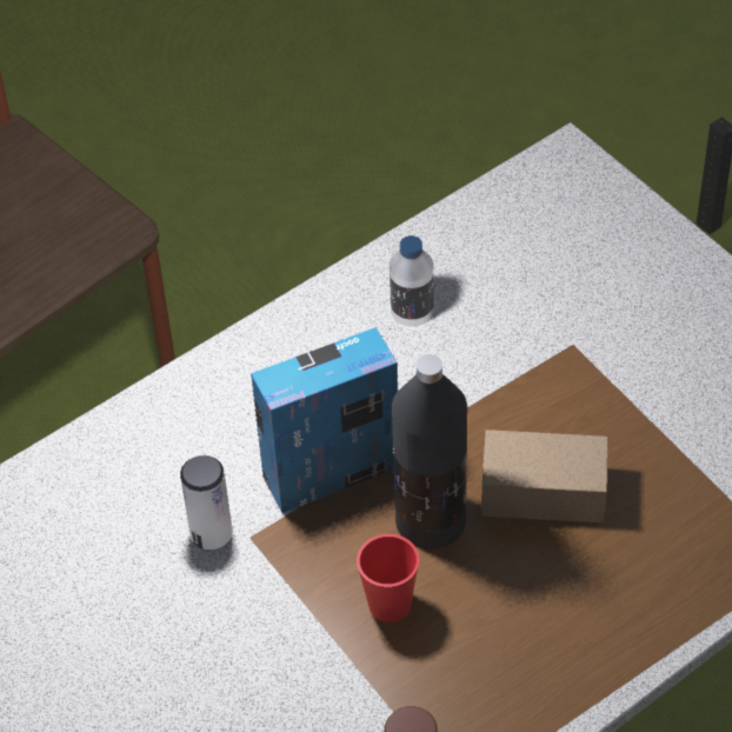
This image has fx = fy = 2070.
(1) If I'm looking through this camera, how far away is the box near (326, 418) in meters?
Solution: About 2.48 m
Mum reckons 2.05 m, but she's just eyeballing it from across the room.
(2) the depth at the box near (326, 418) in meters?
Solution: About 2.48 m
